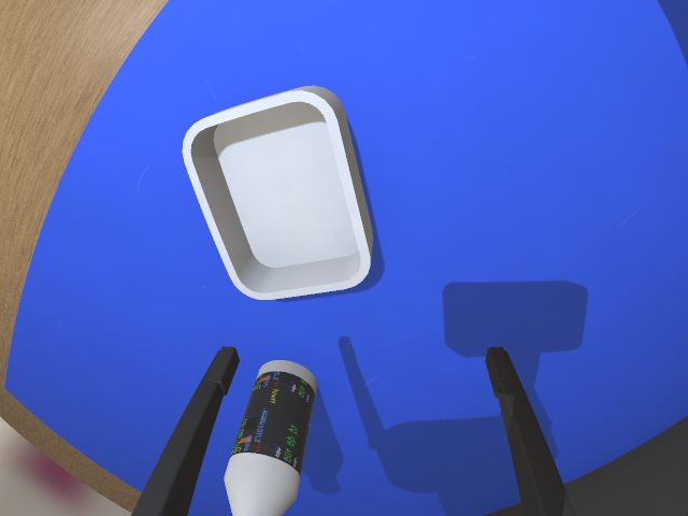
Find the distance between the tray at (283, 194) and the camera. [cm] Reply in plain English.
It's about 26.5cm away.
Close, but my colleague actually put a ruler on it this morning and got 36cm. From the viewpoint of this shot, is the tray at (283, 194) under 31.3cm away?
No.
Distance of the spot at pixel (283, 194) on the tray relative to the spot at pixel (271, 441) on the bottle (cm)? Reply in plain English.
Straight line: 26cm.
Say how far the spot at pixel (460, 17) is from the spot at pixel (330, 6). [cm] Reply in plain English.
Straight line: 11cm.
